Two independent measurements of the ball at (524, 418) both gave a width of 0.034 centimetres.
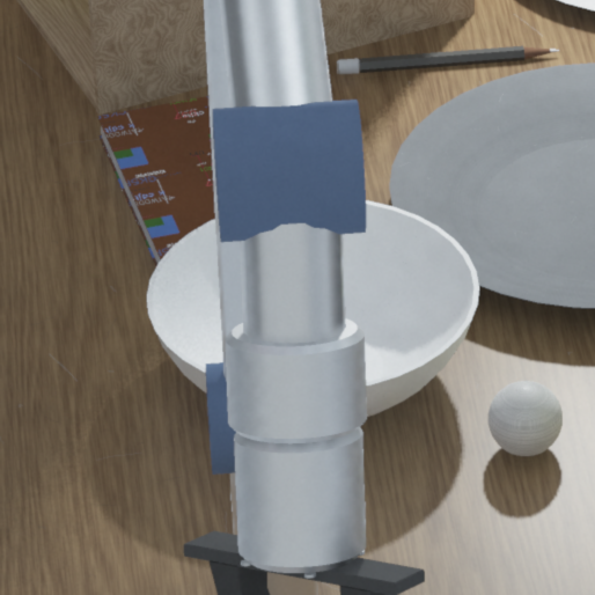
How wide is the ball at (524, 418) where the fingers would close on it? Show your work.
0.034 centimetres can't be right, so I'll go by the picture.
Distance ≈ 280.0 cm
Edge pixels: (489, 418), (562, 418)
Size in the image = 562 - 489 = 73 px
Focal length ≈ 4940 px
Physical size = distance · size in the image / focal length = 280.0 · 73 / 4940 = 4.1 cm
